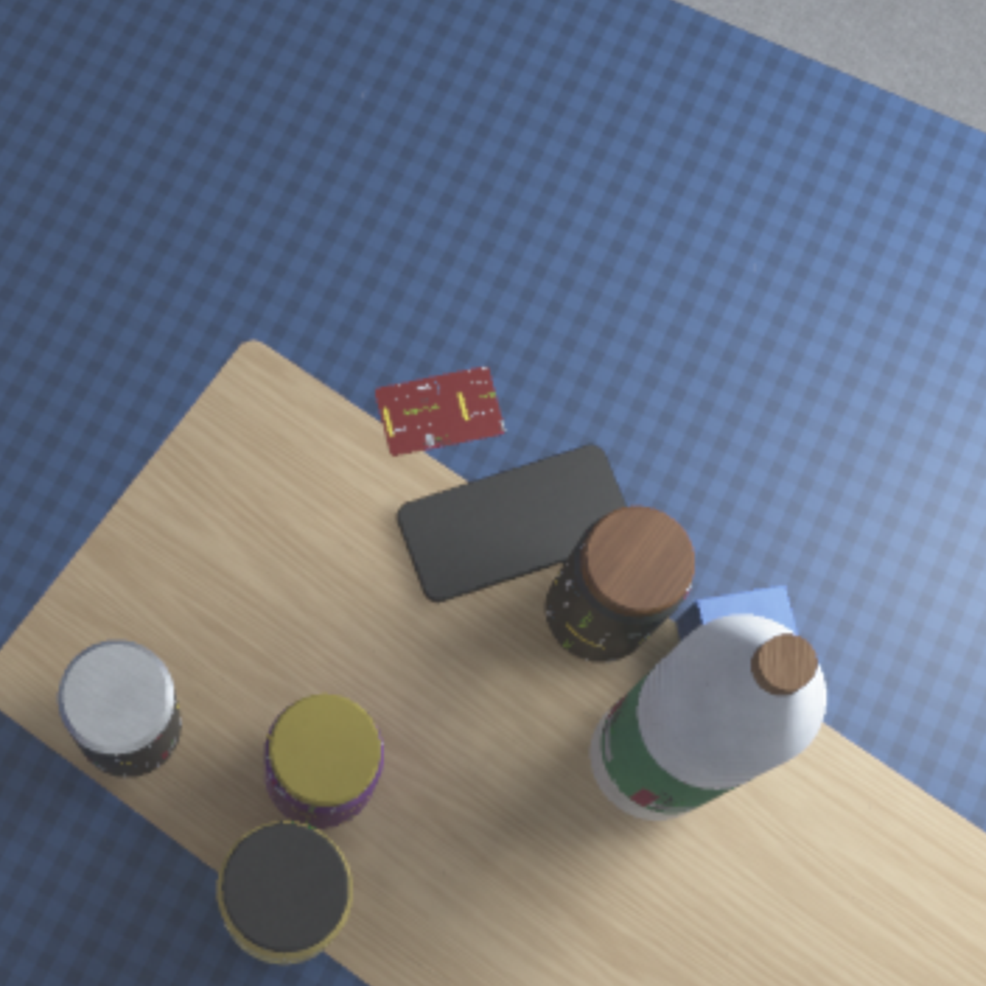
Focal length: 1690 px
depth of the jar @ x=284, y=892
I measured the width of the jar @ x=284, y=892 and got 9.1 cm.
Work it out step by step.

Physical size = 9.1 cm (given)
Endpoints: (219, 892), (351, 892)
Size in the image = 351 − 219 = 132 px
Depth = focal length × physical size / size in the image = 1690 × 9.1 / 132 = 116.5 cm
